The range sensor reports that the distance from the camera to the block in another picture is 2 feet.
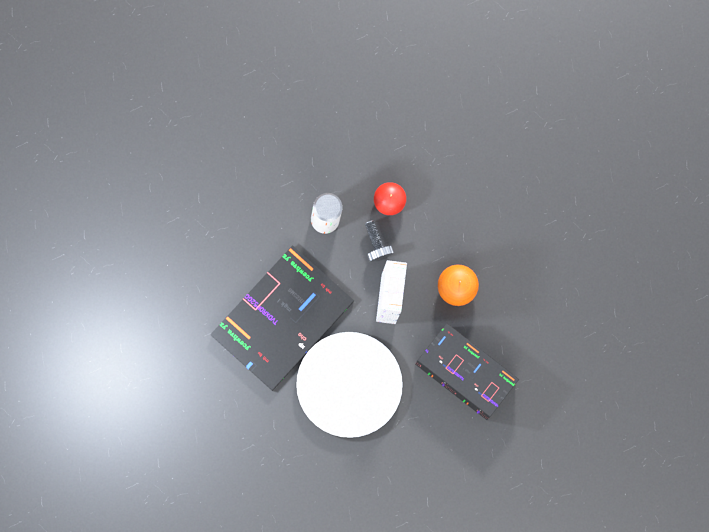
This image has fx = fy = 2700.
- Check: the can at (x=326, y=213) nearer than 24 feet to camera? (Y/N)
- Y
